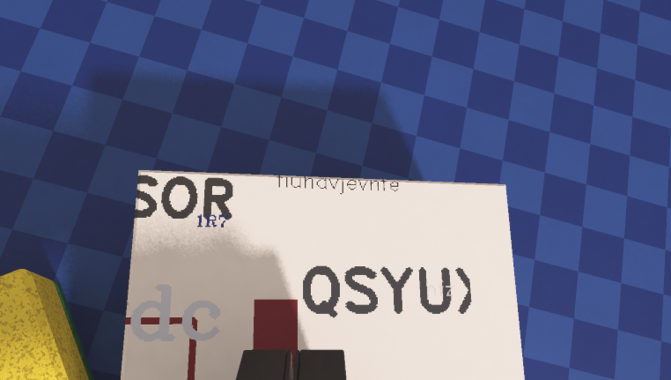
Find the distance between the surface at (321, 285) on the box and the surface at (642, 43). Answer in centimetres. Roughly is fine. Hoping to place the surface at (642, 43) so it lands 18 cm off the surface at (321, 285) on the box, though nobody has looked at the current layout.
Roughly 20 cm
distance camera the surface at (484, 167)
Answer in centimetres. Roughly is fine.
Roughly 22 cm
